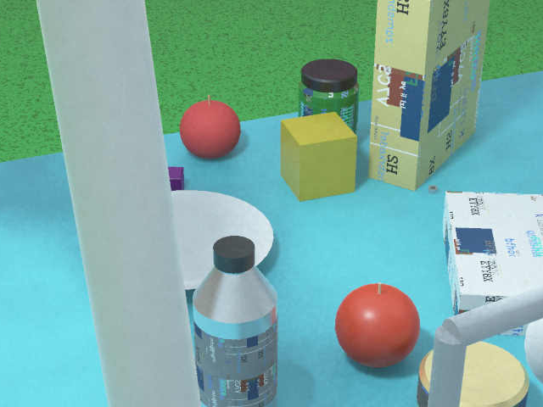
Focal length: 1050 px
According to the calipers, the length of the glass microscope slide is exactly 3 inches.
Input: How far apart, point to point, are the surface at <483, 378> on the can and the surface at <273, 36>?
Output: 110.8 inches
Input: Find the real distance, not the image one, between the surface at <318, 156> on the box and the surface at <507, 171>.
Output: 8.9 inches
